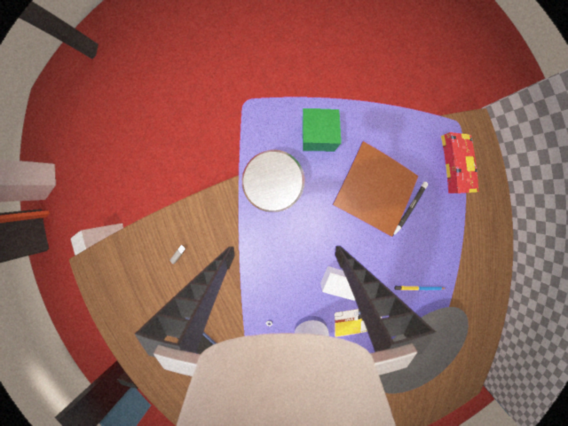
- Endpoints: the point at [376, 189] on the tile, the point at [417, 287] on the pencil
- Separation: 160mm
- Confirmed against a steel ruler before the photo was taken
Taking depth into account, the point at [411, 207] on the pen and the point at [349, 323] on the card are 184mm apart.
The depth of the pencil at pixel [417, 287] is 242mm.
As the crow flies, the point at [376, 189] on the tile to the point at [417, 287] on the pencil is 160mm.
